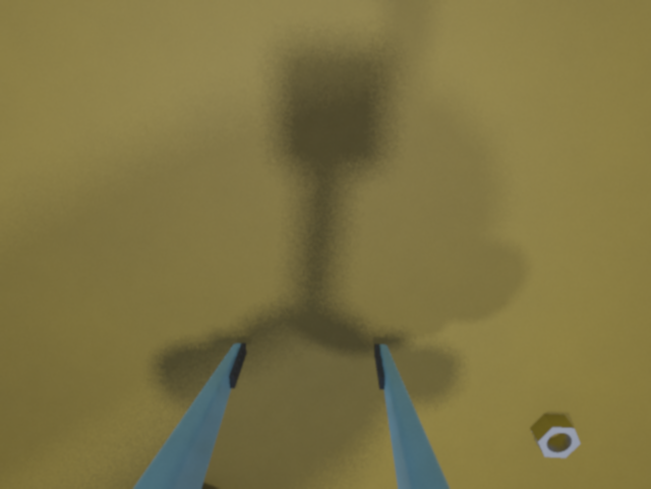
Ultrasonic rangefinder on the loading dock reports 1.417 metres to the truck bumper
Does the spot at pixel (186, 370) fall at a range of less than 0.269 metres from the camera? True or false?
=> true
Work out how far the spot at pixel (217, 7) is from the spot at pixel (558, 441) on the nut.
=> ~0.223 metres
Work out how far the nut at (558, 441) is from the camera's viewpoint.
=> Maybe 0.201 metres.
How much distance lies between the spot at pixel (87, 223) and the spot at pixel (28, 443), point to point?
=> 0.115 metres
